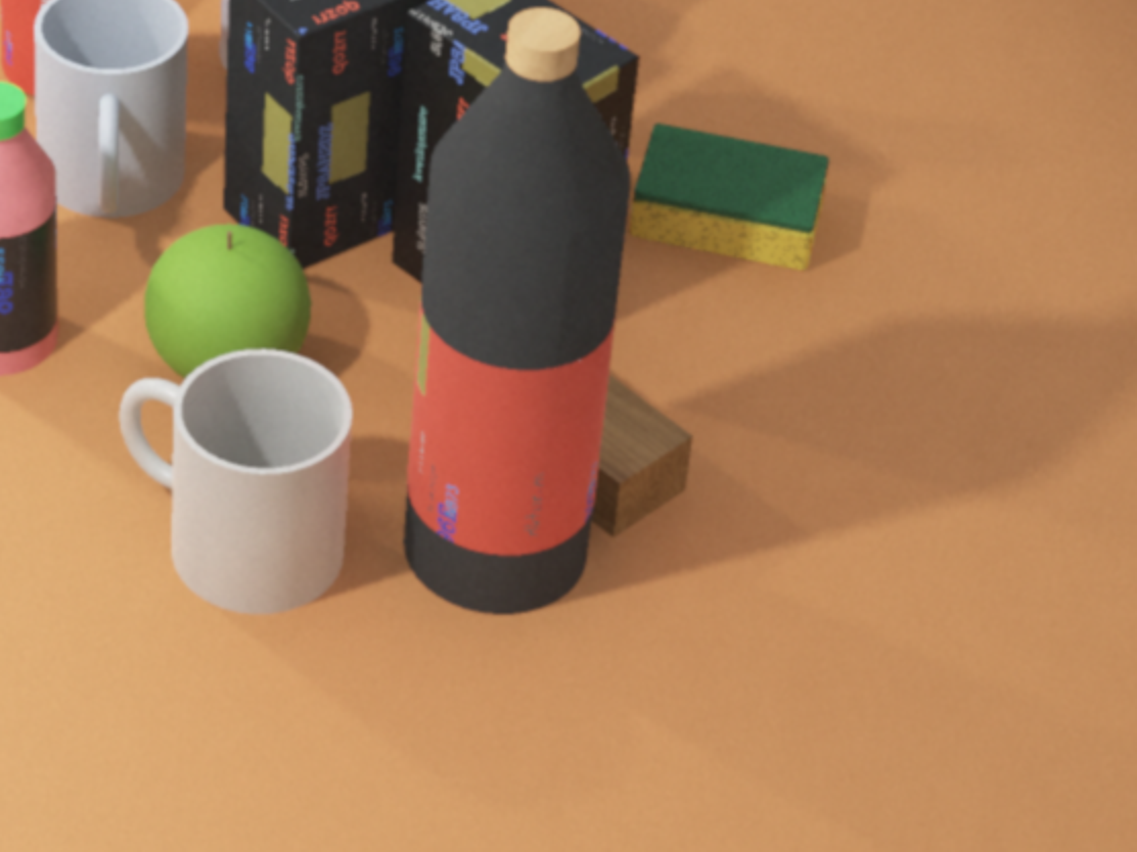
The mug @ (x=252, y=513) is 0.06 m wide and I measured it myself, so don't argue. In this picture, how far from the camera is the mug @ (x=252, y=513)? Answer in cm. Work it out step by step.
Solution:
Real size = 6.0 cm (given)
Endpoints: (172, 507), (349, 455)
Size in pixels = sqrt((349 - 172)^2 + (507 - 455)^2) = 184 px
Focal length ≈ 3450 px
Depth = focal length * real size / size in pixels = 3450 * 6.0 / 184 = 112.5 cm
